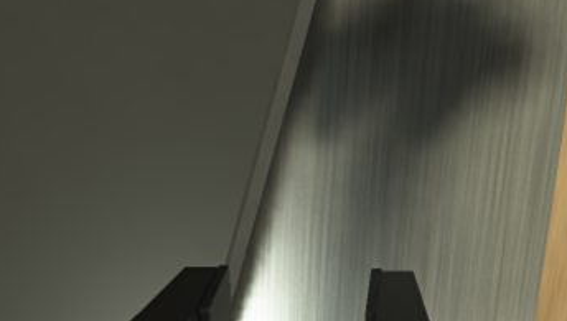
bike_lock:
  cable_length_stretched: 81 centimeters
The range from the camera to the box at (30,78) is 20 centimeters.
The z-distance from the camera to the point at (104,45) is 19 centimeters.
